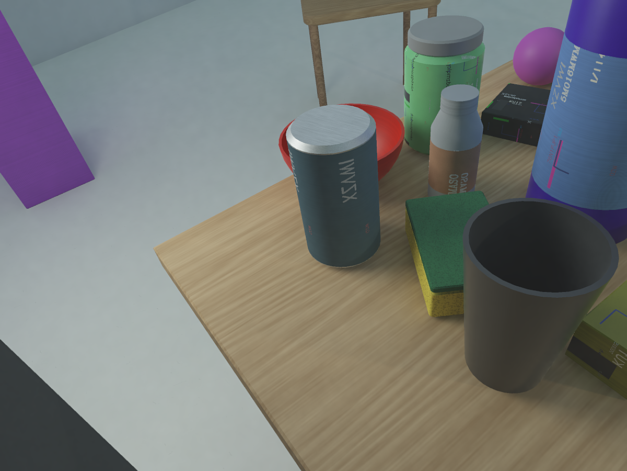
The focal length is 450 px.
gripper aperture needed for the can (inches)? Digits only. 2.4
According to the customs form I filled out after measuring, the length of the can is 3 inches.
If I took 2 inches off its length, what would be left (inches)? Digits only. 1
